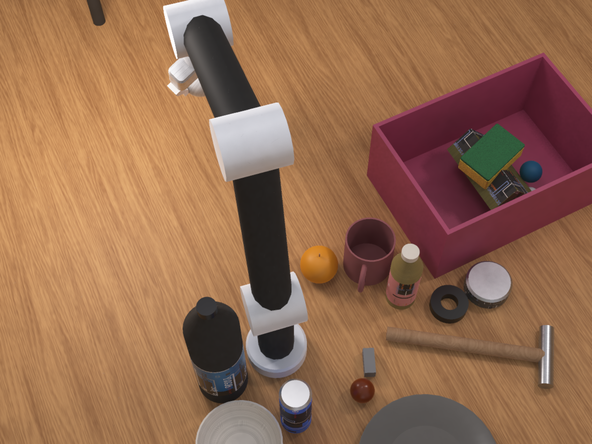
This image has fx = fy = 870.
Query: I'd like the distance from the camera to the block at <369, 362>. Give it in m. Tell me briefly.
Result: Roughly 1.52 m from the viewpoint.
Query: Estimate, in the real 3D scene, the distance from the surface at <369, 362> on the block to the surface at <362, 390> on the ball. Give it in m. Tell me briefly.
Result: Estimated: 0.06 m.
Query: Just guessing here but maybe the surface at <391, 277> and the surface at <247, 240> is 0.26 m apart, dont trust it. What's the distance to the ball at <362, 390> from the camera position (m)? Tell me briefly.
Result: Somewhere near 1.48 m.
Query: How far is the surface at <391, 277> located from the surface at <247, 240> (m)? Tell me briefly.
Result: Around 0.39 m, point to point.
